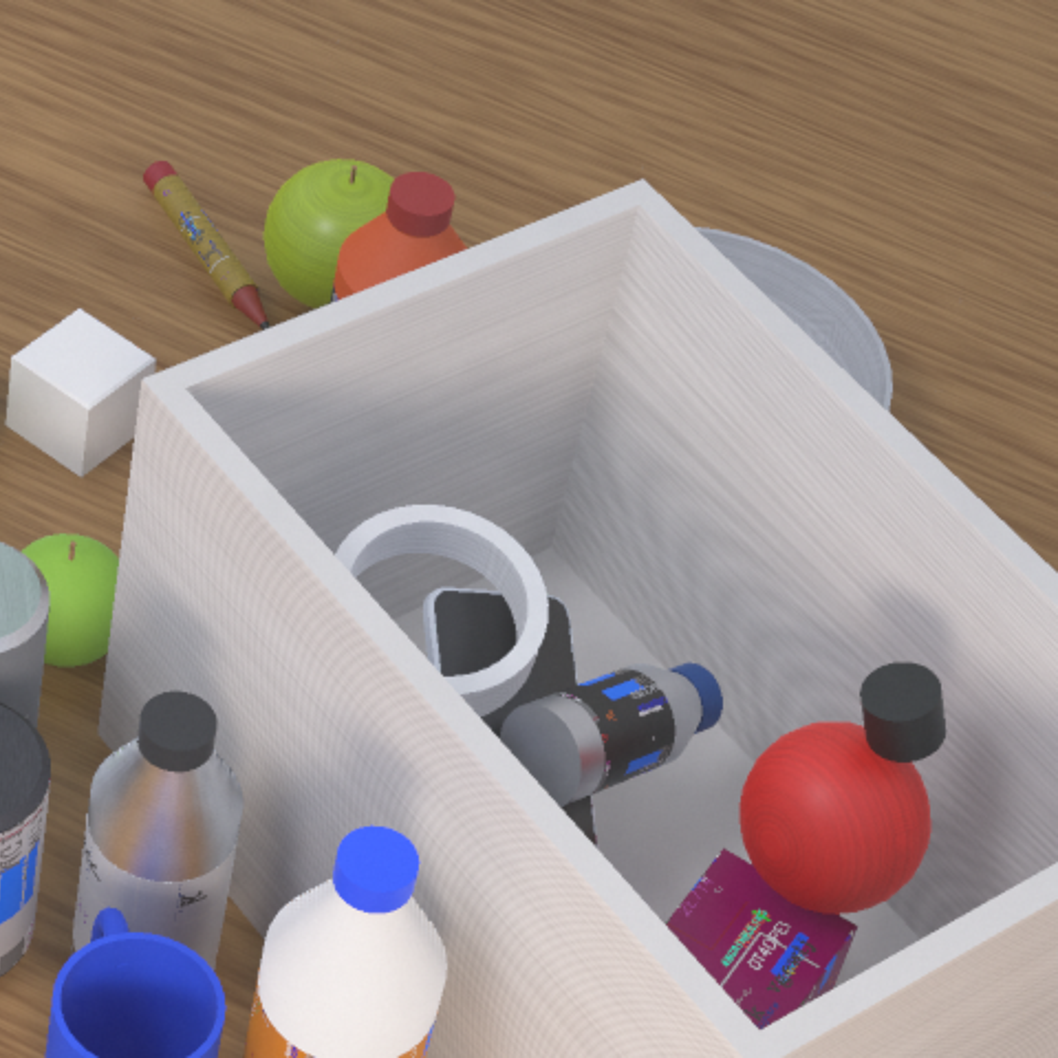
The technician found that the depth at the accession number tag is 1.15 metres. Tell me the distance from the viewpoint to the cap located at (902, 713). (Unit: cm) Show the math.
True size ≈ 3.0 cm
Edges: (865, 717), (941, 707)
Size in pixels = √((941 - 865)² + (717 - 707)²) = 77 px
Focal length ≈ 3470 px
Distance from the camera = focal length × true size / size in pixels = 3470 × 3.0 / 77 = 135.2 cm
